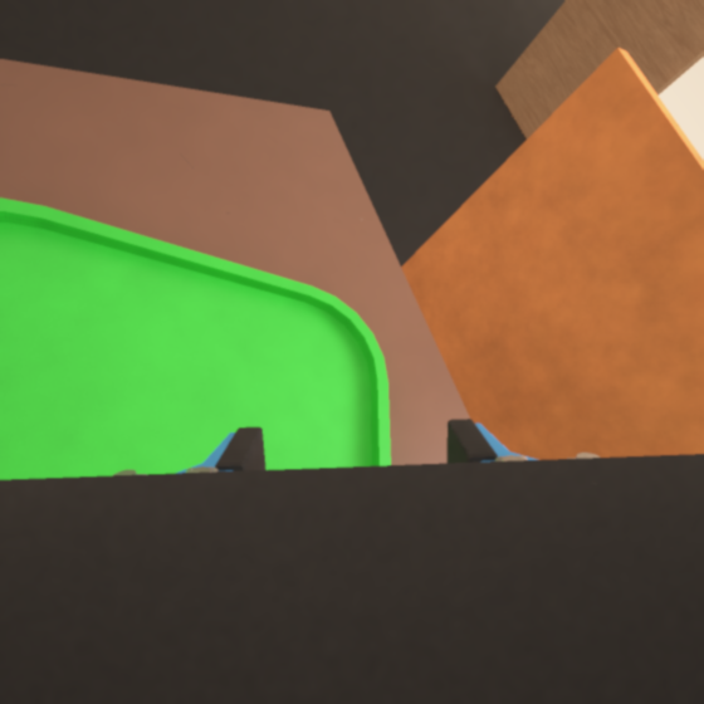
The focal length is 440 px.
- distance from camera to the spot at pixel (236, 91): 1415 mm
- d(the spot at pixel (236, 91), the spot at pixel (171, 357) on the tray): 1478 mm
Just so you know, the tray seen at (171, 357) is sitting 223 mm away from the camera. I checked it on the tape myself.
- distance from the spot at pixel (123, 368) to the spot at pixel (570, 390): 520 mm
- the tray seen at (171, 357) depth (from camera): 223 mm
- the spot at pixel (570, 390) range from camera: 559 mm
